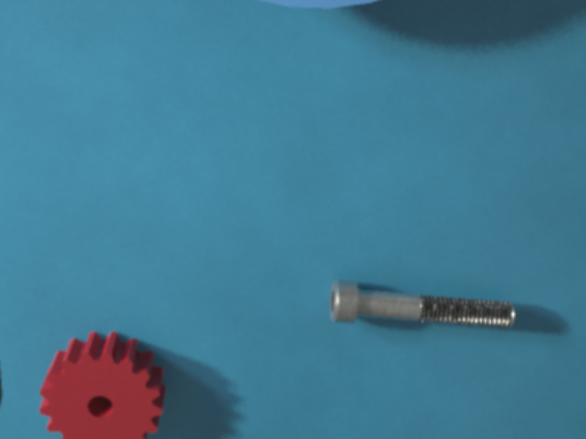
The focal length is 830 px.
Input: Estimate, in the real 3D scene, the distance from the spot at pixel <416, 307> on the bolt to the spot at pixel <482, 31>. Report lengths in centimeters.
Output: 9.9
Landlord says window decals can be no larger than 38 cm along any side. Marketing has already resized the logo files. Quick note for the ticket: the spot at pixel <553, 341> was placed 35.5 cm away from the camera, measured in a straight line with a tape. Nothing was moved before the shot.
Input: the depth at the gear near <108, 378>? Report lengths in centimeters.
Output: 32.9
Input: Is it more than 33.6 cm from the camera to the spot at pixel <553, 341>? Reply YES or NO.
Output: YES.
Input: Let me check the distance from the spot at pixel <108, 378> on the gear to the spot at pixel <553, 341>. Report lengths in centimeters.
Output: 18.4
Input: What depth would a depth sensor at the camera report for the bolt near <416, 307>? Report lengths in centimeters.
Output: 33.1
